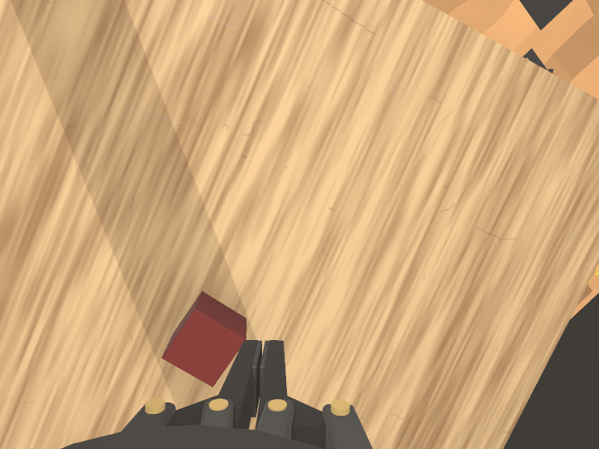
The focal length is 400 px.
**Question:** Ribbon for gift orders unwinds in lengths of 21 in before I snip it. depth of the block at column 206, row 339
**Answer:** 7.5 in.

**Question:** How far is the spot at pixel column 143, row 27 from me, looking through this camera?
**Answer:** 7.6 in.

